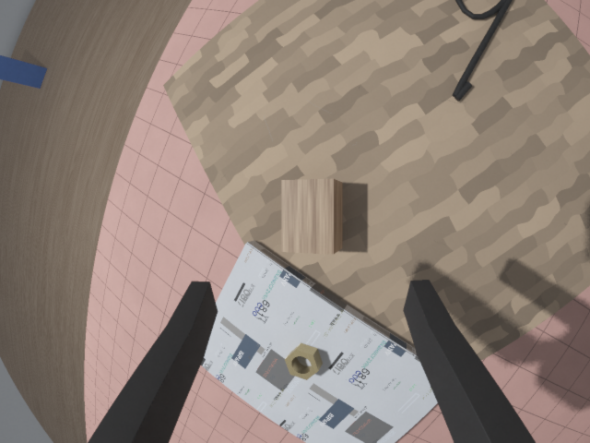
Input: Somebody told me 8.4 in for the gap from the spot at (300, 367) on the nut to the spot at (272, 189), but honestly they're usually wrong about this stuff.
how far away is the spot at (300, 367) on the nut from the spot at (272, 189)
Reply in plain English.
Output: 6 in
